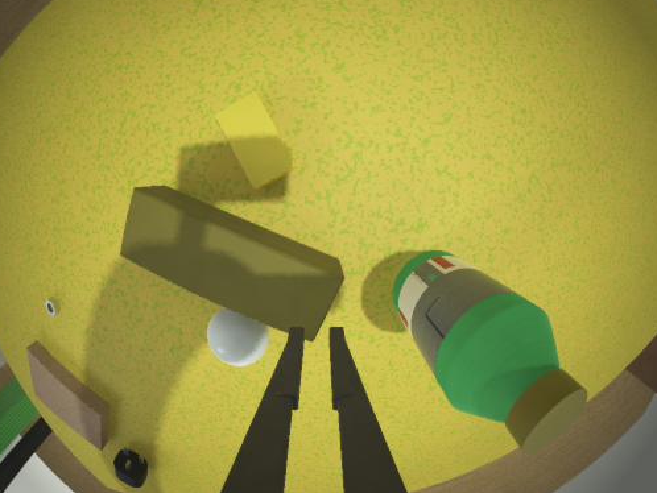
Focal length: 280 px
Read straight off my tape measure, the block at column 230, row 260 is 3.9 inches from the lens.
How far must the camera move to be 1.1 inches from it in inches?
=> 2.8 inches
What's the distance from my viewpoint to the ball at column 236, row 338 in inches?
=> roughly 4.2 inches
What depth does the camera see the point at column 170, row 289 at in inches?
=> roughly 5.1 inches
